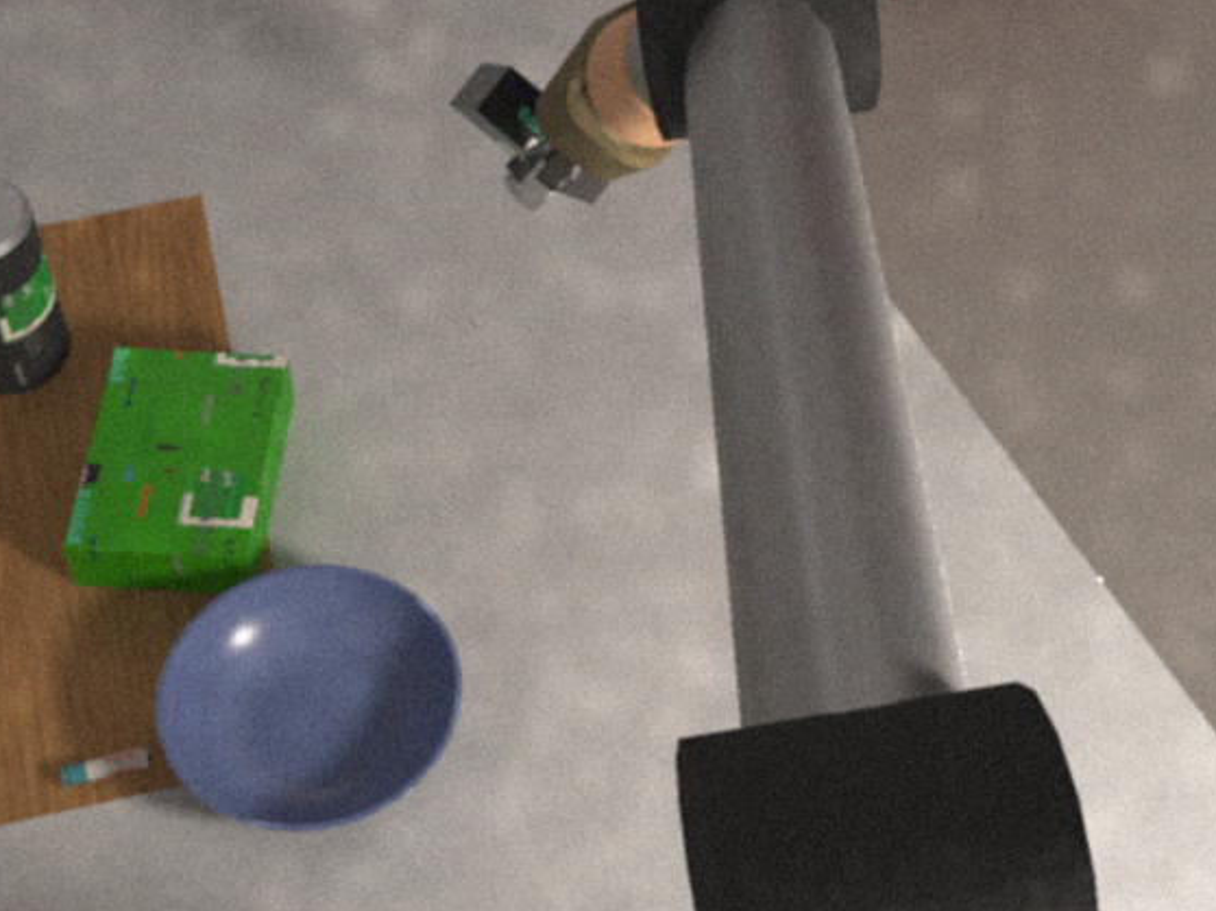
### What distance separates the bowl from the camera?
1.34 m

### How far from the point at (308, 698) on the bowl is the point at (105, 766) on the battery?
0.11 m

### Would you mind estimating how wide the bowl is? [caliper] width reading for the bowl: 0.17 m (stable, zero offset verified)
0.17 m

